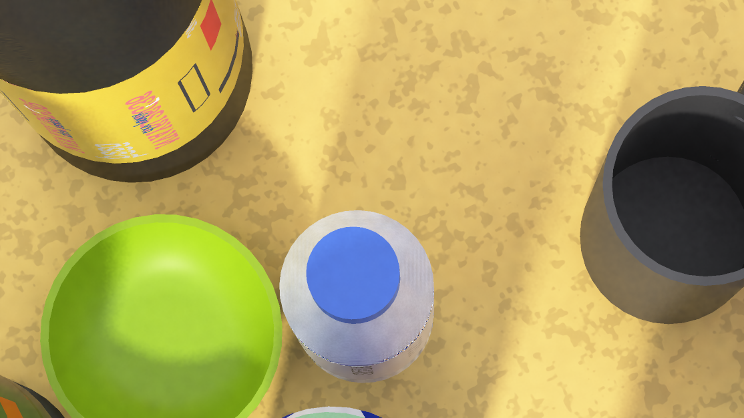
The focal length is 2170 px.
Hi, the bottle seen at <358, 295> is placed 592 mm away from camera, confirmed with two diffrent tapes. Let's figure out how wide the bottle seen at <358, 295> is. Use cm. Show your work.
Distance = 59.2 cm (your figure)
Endpoints: (280, 296), (433, 296)
Span in pixels = 433 - 280 = 153 px
Actual span = distance · span in pixels / focal length = 59.2 · 153 / 2170 = 4.2 cm
